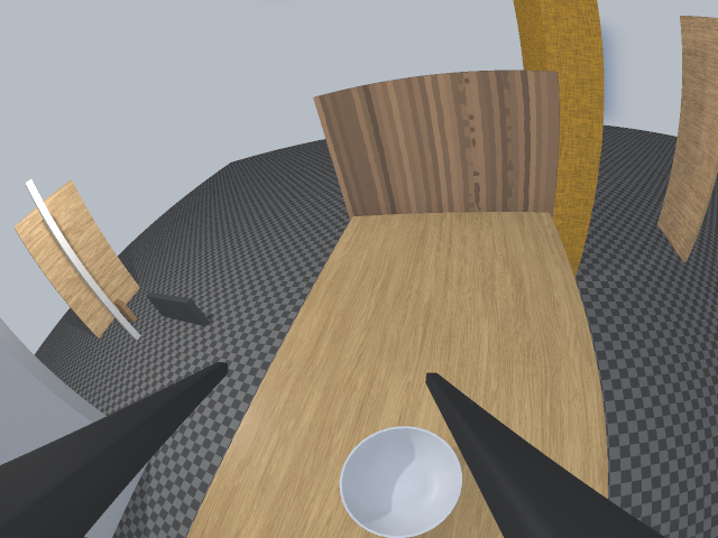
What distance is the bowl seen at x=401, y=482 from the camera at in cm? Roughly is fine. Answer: ~31 cm.
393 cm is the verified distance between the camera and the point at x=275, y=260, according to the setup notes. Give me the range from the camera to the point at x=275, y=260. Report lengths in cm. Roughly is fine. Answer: 393 cm.
